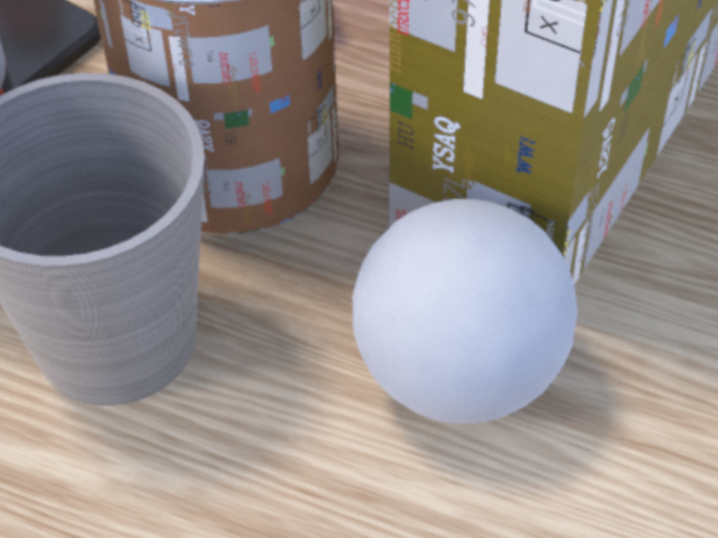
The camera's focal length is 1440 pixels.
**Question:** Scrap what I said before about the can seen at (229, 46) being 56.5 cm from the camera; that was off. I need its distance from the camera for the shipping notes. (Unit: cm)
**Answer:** 42 cm

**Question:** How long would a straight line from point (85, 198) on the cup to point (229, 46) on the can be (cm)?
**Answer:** 7.1 cm

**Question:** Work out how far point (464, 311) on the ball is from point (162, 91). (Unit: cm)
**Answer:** 10.9 cm

